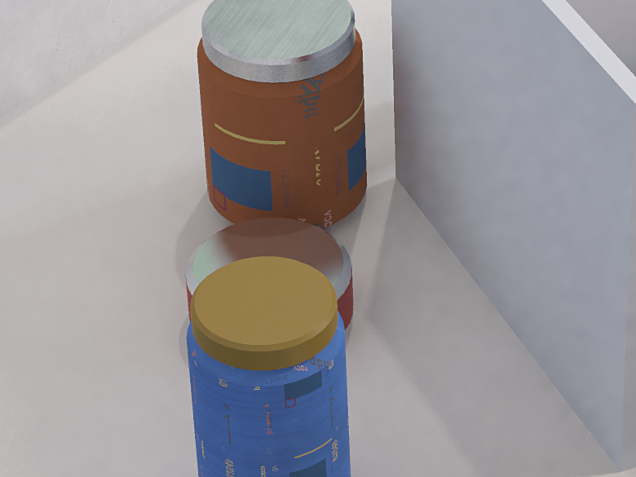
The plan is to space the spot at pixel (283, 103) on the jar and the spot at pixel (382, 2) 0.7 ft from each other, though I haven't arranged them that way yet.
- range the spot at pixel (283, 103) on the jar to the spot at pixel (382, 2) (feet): 0.8
